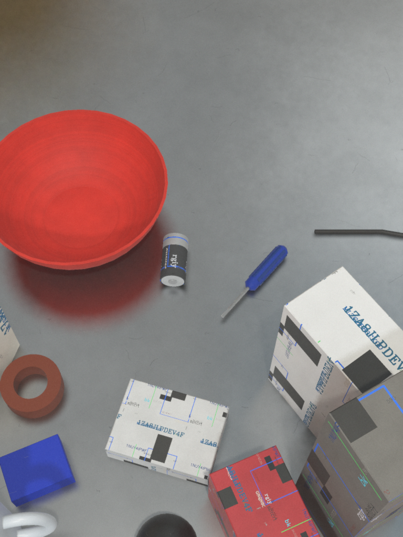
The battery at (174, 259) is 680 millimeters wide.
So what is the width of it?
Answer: That 680 millimeters doesn't fit this picture. I'd estimate 25 millimeters.
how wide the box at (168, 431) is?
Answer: 97 millimeters.
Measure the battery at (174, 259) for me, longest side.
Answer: 56 millimeters.
